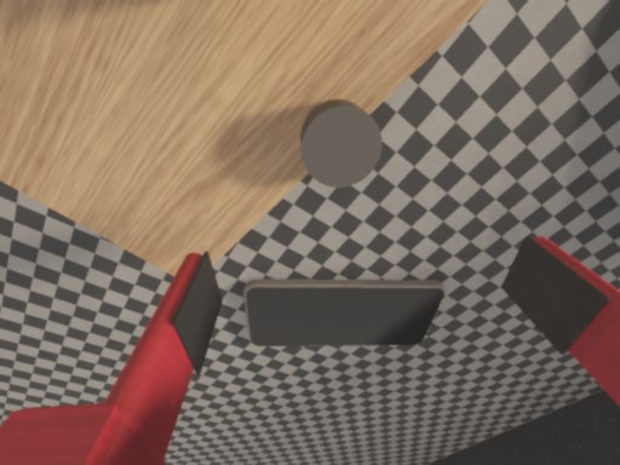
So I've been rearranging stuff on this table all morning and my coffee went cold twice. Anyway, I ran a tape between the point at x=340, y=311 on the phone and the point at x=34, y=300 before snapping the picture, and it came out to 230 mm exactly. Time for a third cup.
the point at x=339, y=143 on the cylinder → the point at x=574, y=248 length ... 201 mm
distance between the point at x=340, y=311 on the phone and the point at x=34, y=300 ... 230 mm
